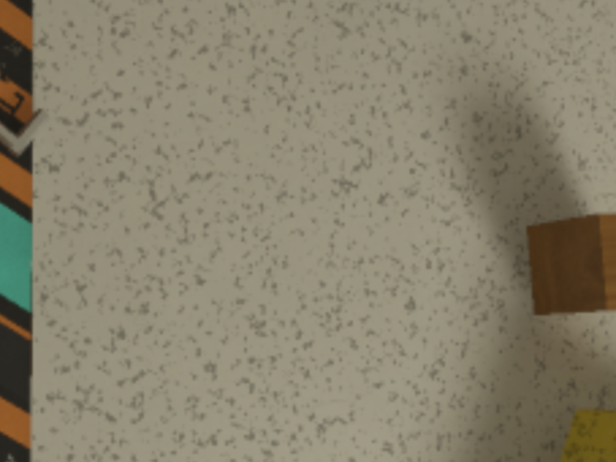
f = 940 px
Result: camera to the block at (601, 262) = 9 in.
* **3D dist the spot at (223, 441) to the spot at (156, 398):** 0.7 in
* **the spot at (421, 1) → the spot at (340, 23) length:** 1 in
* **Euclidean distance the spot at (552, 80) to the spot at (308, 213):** 3.3 in
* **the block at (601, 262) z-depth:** 9 in
